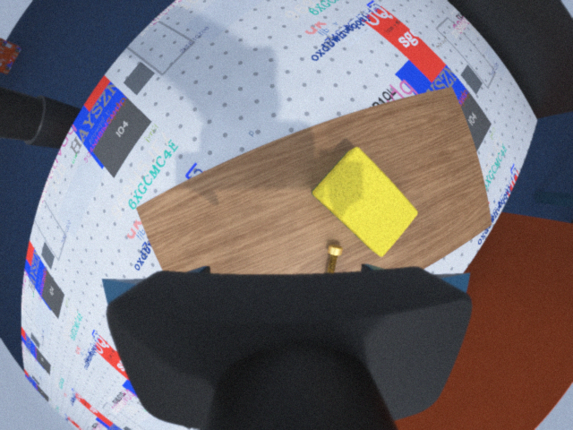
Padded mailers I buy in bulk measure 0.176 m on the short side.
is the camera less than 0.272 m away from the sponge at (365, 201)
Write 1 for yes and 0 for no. 1
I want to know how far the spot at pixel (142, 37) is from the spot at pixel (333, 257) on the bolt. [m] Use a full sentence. From the spot at pixel (333, 257) on the bolt to the spot at pixel (142, 37) it is 0.392 m.
